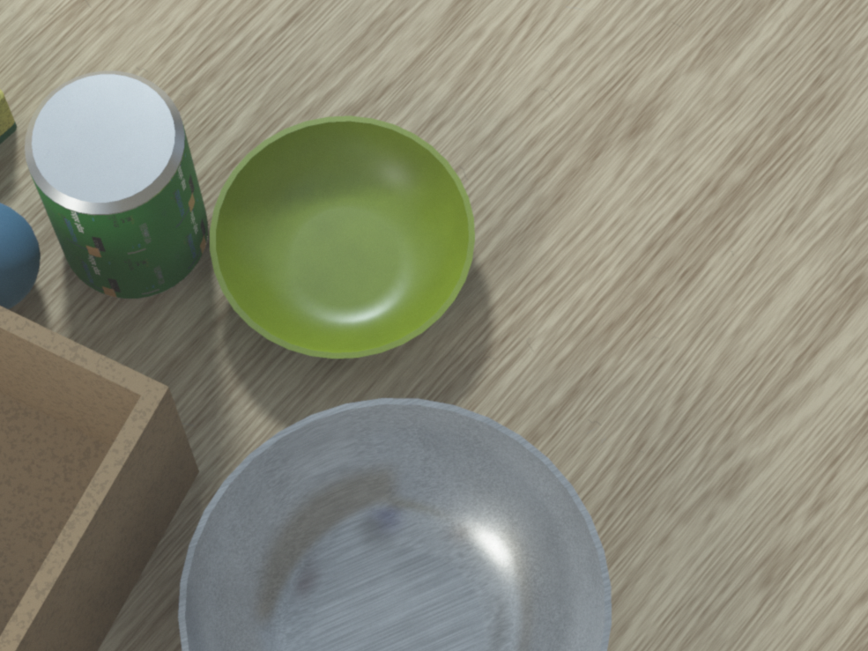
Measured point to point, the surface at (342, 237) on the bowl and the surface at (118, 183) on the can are 14 cm apart.
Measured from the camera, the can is 101 cm away.
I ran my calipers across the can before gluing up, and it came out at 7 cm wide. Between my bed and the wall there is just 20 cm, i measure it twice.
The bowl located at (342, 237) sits 110 cm from the camera.
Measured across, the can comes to 7 cm.
